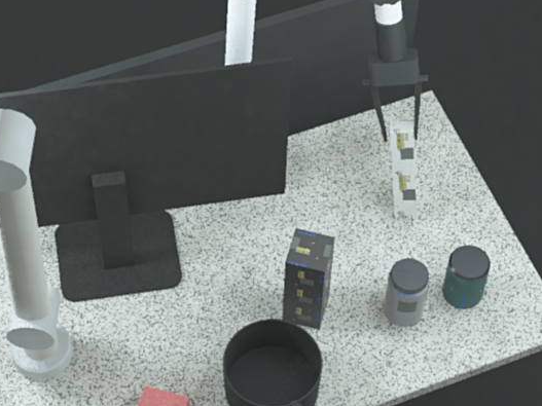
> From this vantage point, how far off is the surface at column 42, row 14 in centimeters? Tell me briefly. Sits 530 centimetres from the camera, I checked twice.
530 centimetres.
